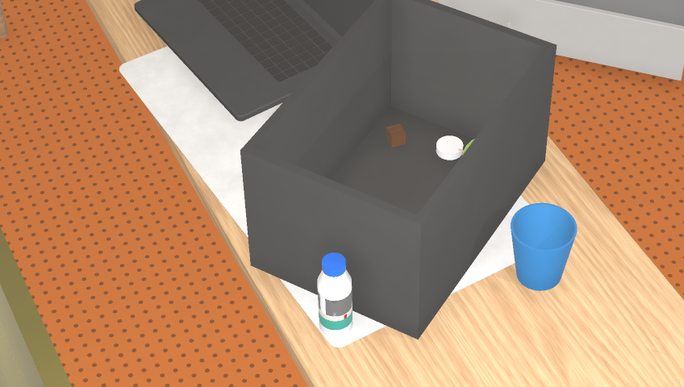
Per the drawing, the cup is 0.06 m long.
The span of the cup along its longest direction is 0.06 m.
